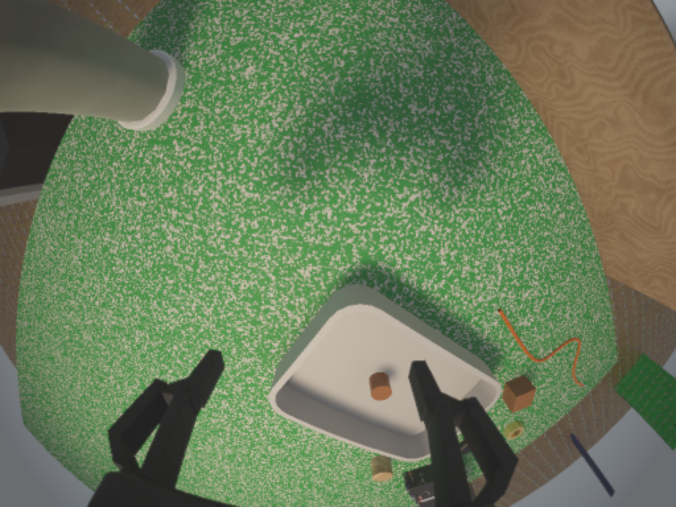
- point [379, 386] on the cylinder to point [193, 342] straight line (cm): 22.4
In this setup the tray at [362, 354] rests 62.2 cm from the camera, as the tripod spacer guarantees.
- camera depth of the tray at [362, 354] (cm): 62.2
